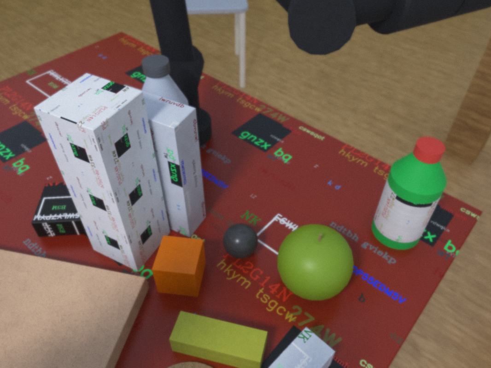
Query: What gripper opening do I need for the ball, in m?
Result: 0.041 metres
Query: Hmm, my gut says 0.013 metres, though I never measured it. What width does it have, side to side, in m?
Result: 0.041 metres
